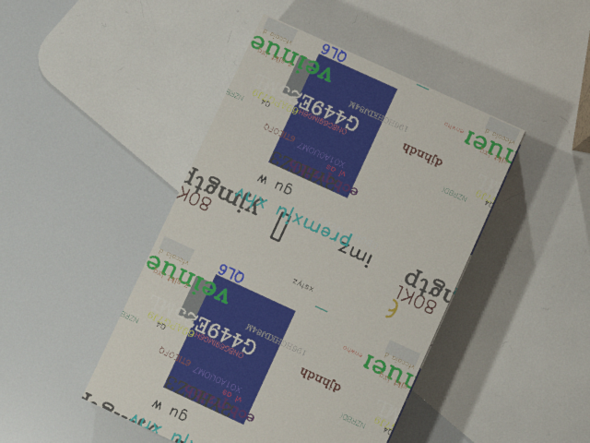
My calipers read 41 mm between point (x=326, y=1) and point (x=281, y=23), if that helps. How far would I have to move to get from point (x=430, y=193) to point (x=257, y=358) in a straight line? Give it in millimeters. ~113 mm
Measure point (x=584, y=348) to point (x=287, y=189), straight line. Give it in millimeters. ~165 mm
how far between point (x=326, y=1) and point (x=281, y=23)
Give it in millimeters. 41 mm
